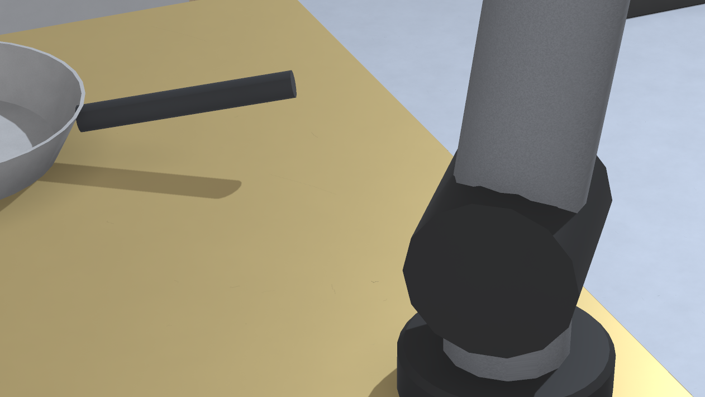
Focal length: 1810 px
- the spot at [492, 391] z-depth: 110 centimeters
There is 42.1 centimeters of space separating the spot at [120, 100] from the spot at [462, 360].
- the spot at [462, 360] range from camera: 111.6 centimeters
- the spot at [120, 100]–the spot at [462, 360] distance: 42.1 centimeters
